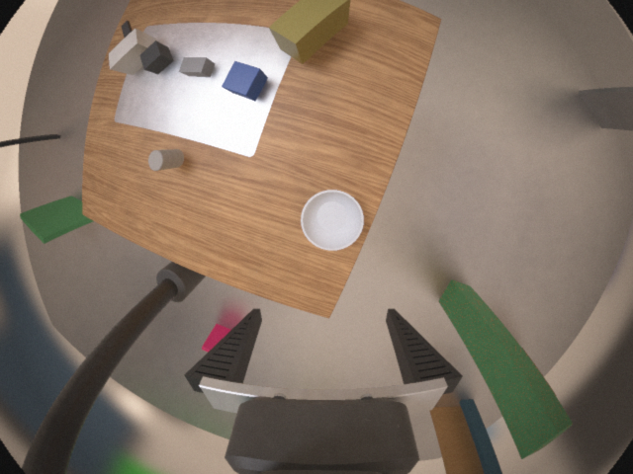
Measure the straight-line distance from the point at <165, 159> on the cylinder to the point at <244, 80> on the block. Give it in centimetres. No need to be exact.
19 cm

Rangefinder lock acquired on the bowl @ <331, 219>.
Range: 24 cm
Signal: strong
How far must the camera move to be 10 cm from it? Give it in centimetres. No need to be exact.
14 cm

